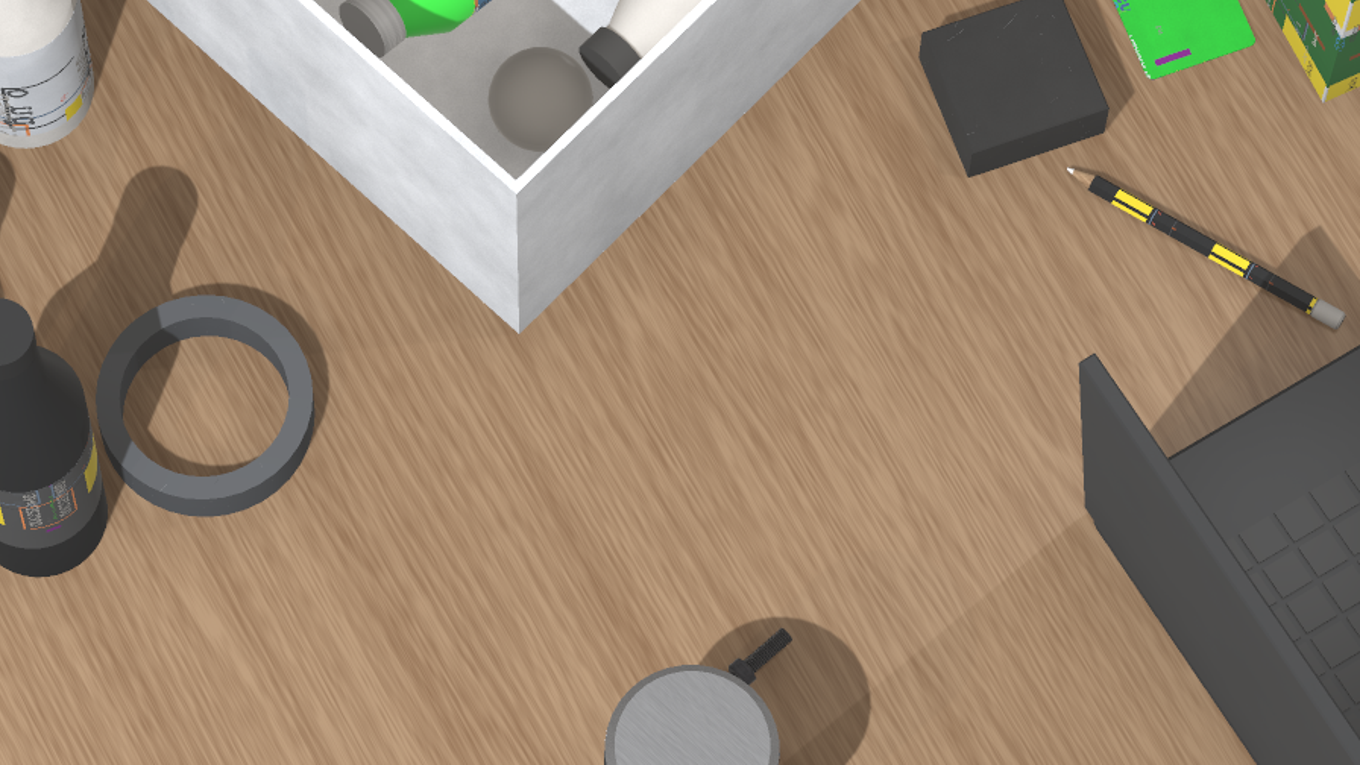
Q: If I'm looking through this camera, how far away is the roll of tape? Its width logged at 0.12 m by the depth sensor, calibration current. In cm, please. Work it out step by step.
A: Real span = 12.0 cm, as given
Endpoints: (97, 418), (311, 394)
Span in the image = sqrt((311 - 97)^2 + (418 - 394)^2) = 215 px
Focal length: about 6180 px
Distance from the camera = focal length * real span / span in the image = 6180 * 12.0 / 215 = 344.9 cm
